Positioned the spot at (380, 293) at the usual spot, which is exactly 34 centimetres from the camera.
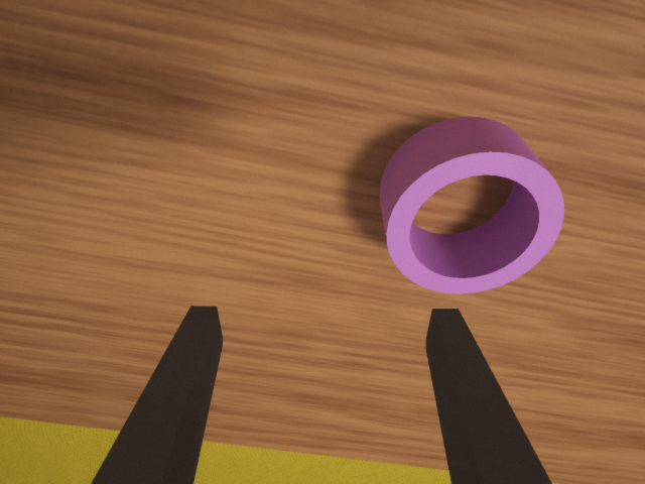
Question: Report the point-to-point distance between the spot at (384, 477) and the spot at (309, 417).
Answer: 178.3 centimetres

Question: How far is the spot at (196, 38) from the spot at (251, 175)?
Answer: 8.1 centimetres

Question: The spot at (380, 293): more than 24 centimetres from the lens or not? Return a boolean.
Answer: True

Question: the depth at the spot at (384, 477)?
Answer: 198.5 centimetres

